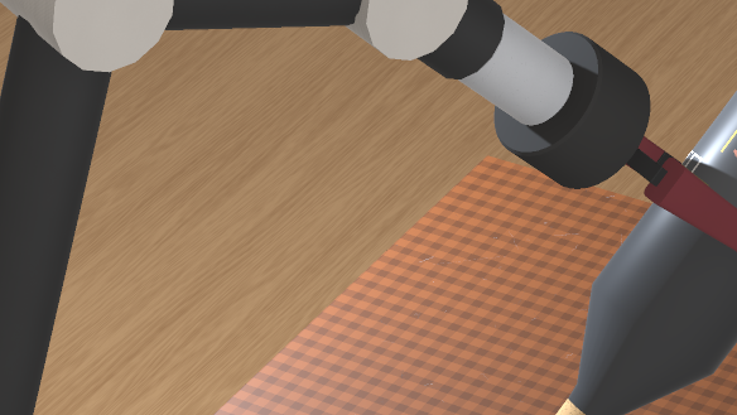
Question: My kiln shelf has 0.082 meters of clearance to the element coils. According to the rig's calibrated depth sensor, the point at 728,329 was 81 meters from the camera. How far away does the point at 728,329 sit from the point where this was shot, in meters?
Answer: 81 meters can't be right. It looks like about 1.6 meters.

